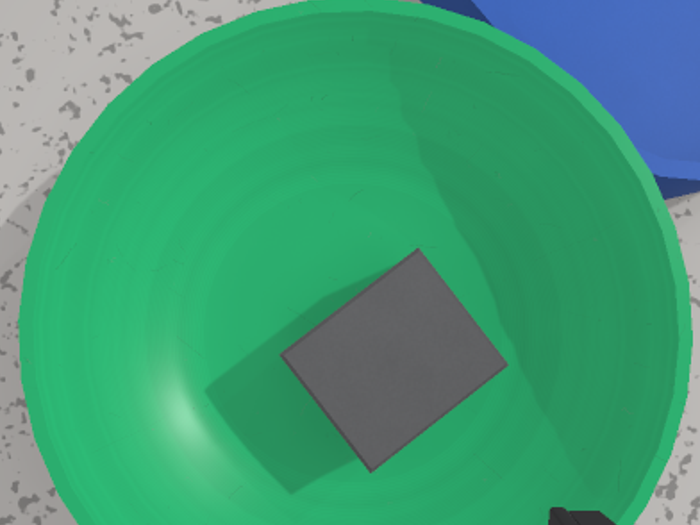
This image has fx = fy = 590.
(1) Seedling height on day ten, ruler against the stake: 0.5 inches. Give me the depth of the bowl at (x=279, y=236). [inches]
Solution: 6 inches
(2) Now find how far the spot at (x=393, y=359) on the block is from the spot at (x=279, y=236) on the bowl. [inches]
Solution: 1.8 inches
